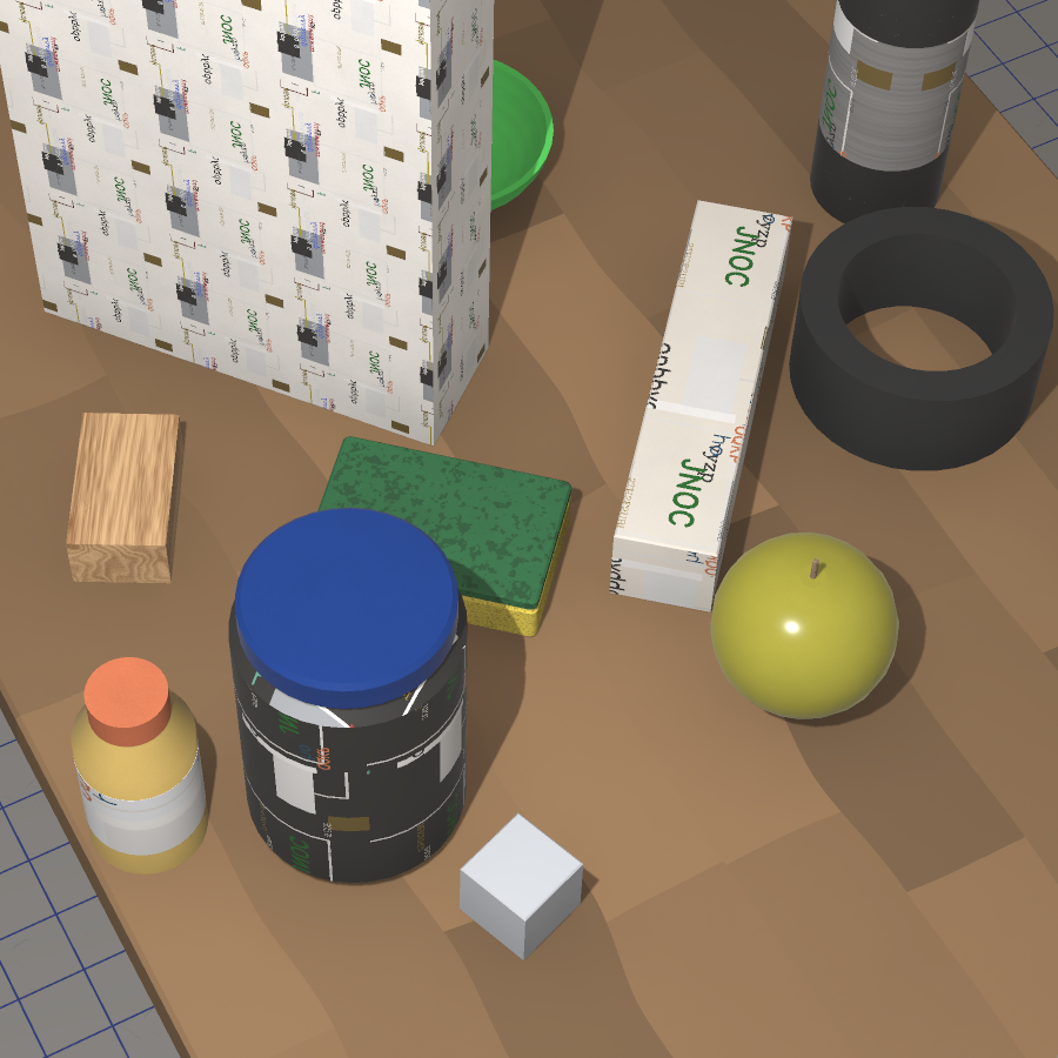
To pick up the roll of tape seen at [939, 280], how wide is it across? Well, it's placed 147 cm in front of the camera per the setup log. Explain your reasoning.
Depth = 147.0 cm (from the question)
Edges: (796, 320), (1044, 358)
Size in the image = √((1044 − 796)² + (358 − 320)²) = 251 px
Focal length ≈ 2830 px
Physical size = depth × size in the image ÷ focal length = 147.0 × 251 ÷ 2830 = 13.0 cm
